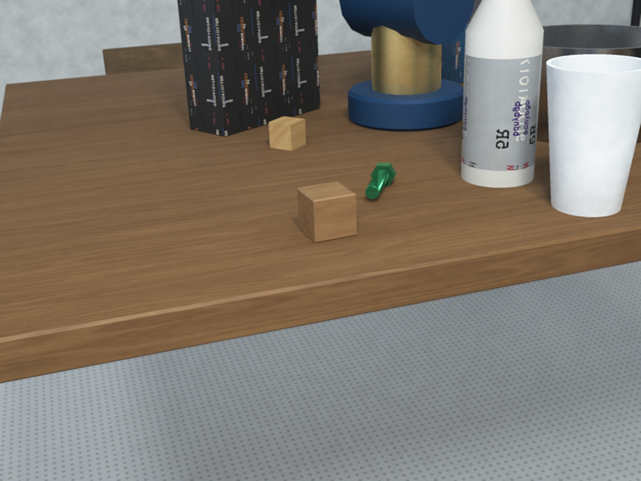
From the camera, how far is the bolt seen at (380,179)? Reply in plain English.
Around 0.674m.

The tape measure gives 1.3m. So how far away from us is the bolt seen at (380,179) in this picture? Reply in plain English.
According to the information above, 1.3m.

